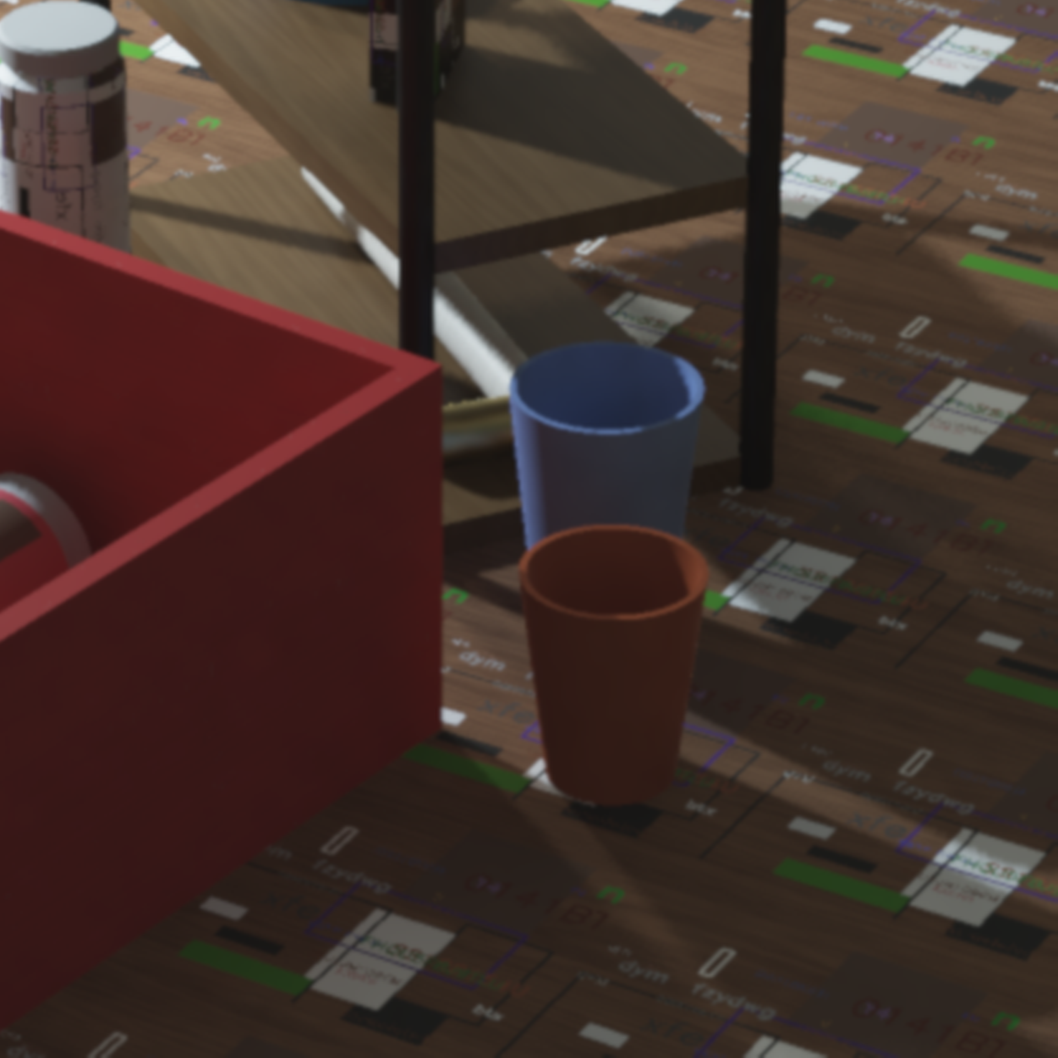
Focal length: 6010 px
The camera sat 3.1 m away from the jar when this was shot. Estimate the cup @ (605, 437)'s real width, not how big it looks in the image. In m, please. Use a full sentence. Measured across, the cup @ (605, 437) comes to 0.08 m.
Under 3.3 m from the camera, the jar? Yes.
